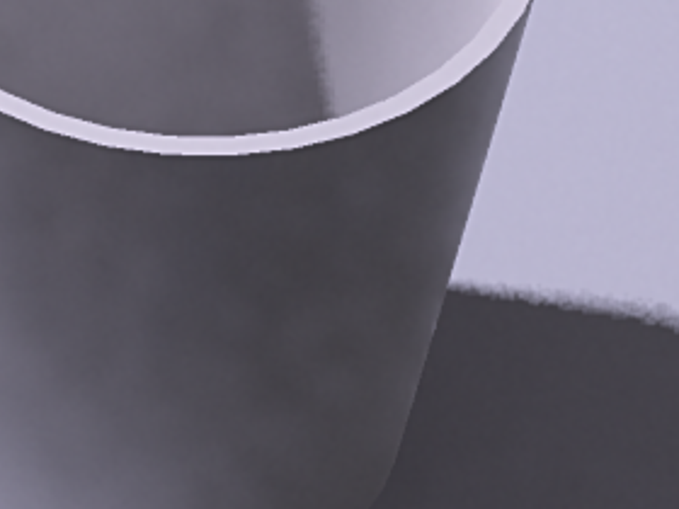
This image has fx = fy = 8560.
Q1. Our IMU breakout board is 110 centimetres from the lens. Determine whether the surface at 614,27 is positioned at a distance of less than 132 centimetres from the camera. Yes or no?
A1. yes

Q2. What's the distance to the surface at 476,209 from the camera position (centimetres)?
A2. It's 112 centimetres away.

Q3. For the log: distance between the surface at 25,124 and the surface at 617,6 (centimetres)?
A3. My estimate is 17 centimetres.

